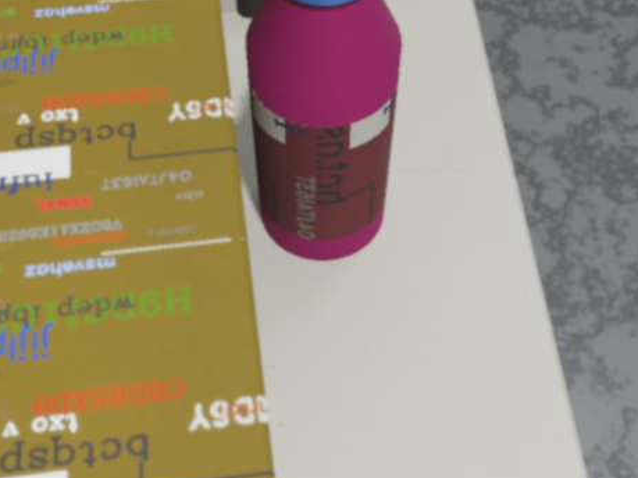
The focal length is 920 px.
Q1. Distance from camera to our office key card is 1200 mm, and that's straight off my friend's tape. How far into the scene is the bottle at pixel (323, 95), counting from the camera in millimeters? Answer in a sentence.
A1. The camera depth at the bottle at pixel (323, 95) is 283 mm.

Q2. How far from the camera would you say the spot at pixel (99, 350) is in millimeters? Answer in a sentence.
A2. Seen from the camera, the spot at pixel (99, 350) lies at a depth of 127 mm.

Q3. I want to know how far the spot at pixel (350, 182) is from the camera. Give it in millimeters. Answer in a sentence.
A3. The distance between the lens and the spot at pixel (350, 182) is 322 mm.

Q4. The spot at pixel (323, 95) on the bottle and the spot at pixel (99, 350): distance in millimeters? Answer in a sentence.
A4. The distance from the spot at pixel (323, 95) on the bottle to the spot at pixel (99, 350) is 170 mm.

